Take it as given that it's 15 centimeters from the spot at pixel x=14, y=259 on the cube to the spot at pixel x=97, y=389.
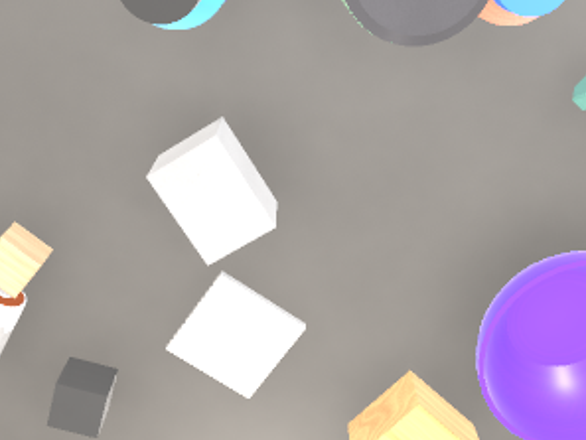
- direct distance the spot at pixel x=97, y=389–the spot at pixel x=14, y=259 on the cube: 15 centimeters
